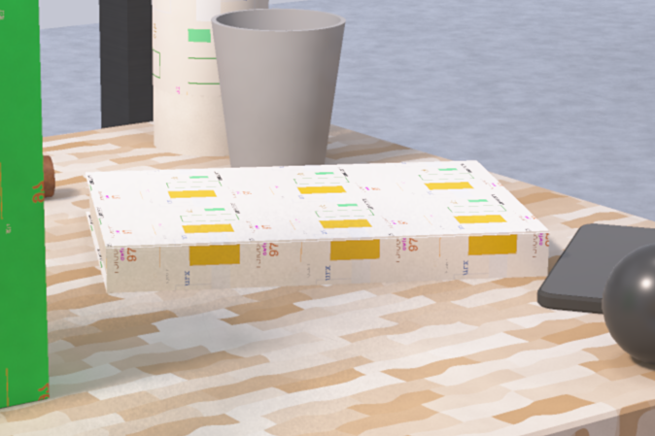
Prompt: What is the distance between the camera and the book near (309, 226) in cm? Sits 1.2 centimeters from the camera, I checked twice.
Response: About 111.5 centimeters, going by the photo. Is 1.2 centimeters a typo?

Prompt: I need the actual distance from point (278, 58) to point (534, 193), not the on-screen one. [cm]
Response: roughly 17.5 centimeters

